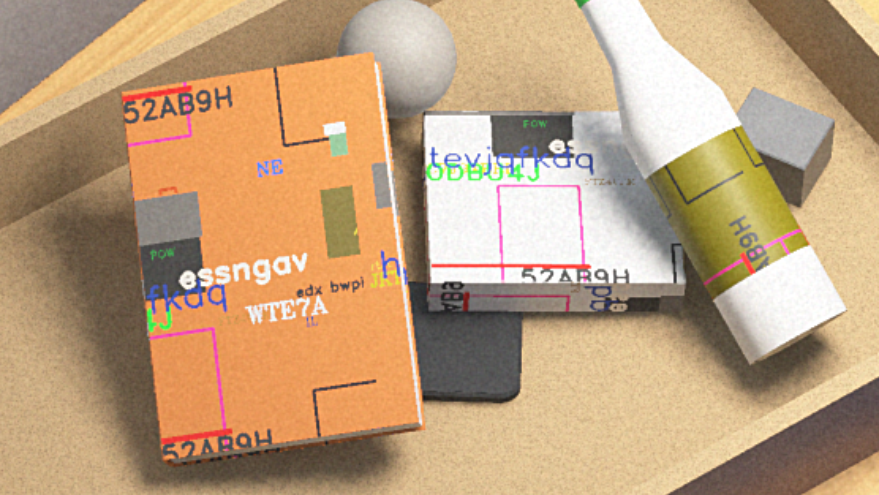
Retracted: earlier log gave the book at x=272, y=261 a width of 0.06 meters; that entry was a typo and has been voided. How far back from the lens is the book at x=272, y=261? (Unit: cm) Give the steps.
Physical size ≈ 14.3 cm
Endpoints: (141, 276), (403, 243)
Size in pixels = √((403 − 141)² + (276 − 243)²) = 264 px
Focal length ≈ 5600 px
Depth = focal length × physical size / size in pixels = 5600 × 14.3 / 264 = 303.3 cm
